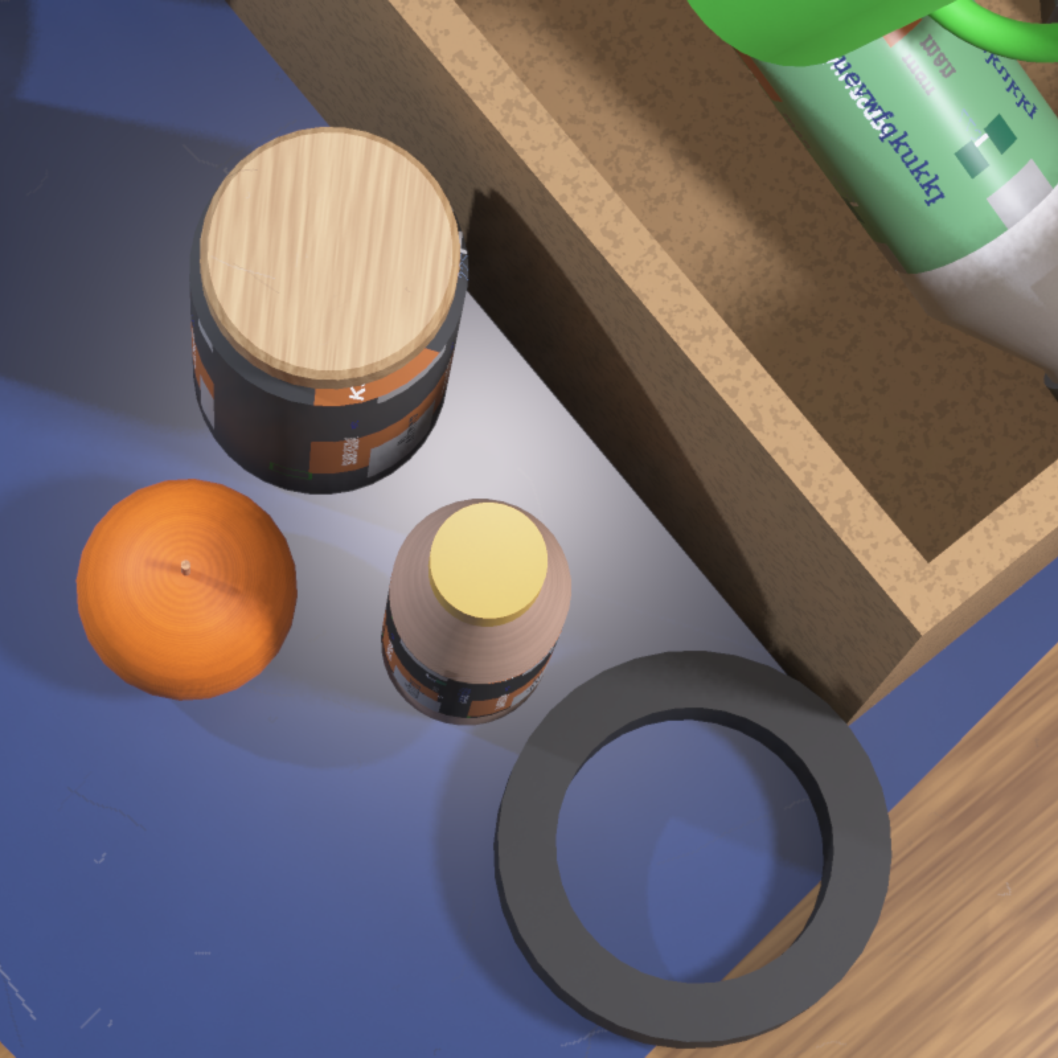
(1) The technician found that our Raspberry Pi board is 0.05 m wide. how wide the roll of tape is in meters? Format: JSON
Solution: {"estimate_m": 0.11}
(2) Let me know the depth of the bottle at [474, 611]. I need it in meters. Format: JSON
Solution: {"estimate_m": 1.22}
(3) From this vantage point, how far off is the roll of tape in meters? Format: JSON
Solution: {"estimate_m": 1.32}
